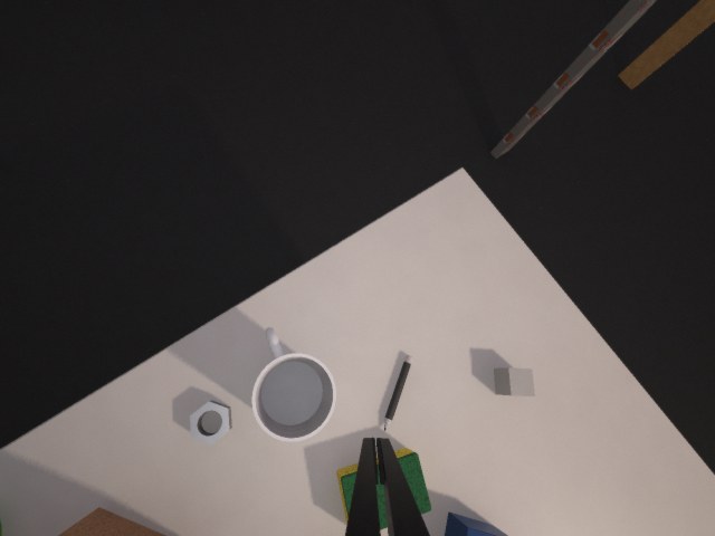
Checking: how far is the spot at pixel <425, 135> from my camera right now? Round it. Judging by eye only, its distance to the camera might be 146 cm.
162 cm

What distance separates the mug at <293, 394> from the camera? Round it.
41 cm

